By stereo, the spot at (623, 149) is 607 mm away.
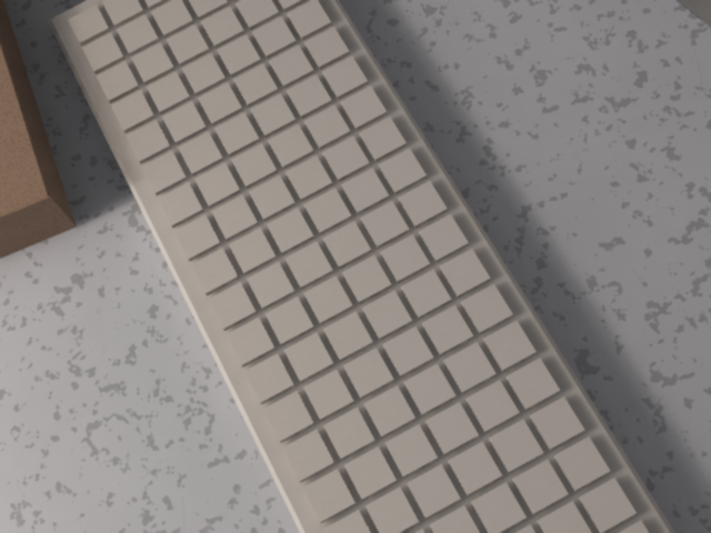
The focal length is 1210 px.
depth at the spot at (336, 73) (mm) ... 626
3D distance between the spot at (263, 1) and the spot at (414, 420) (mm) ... 245
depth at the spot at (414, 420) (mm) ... 554
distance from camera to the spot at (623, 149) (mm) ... 607
